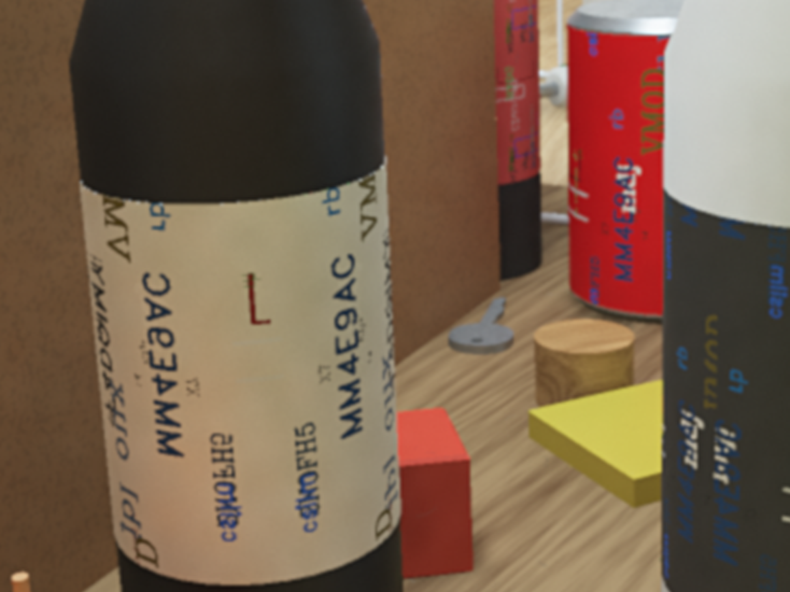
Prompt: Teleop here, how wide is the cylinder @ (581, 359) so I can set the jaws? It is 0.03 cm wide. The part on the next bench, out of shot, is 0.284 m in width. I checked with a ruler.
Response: I think there's been a mix-up: it looks like 0.03 m, not 0.03 cm.

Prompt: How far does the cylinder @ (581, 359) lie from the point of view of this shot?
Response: ~0.443 m.

